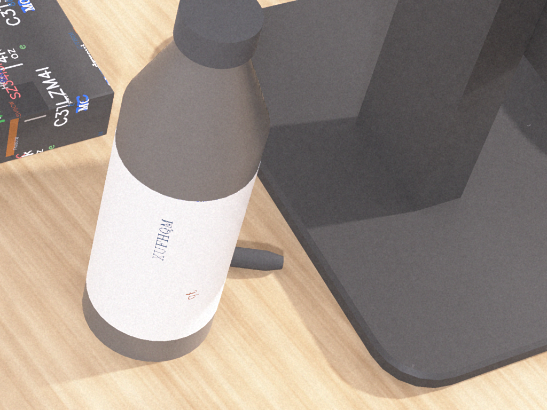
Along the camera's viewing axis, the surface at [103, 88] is 78.7 centimetres out.
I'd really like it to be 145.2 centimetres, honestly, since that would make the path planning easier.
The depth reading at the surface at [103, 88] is 78.7 centimetres.
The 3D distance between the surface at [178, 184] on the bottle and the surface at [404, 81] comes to 16.8 centimetres.
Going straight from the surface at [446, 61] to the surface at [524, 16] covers 4.3 centimetres.
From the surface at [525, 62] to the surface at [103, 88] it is 21.9 centimetres.
